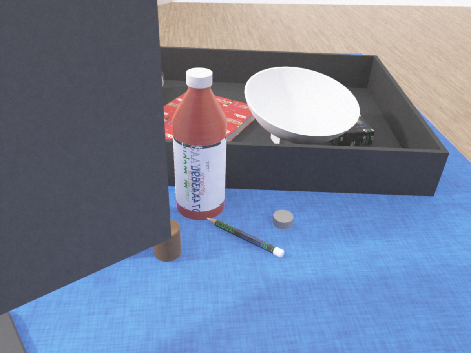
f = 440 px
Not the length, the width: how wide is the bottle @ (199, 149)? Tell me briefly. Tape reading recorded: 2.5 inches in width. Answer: 2.5 inches
